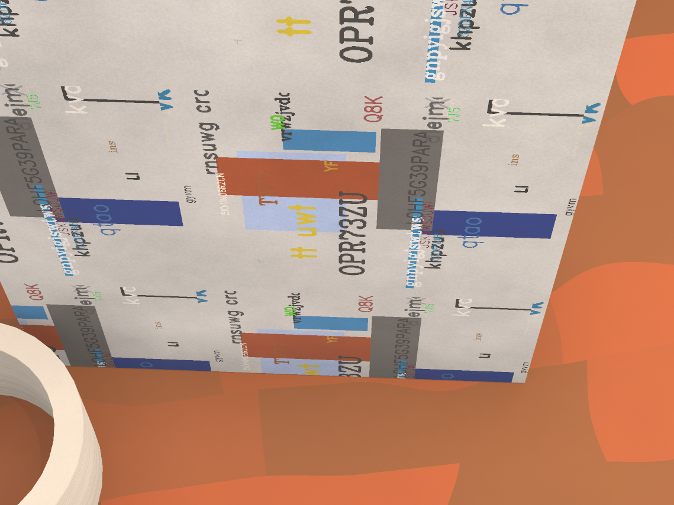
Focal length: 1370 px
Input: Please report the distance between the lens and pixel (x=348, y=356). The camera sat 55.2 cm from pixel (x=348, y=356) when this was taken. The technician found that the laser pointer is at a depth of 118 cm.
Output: 55.2 cm
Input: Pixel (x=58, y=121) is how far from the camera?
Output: Roughly 41.4 cm
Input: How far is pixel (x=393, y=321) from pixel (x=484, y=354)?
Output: Roughly 4.5 cm
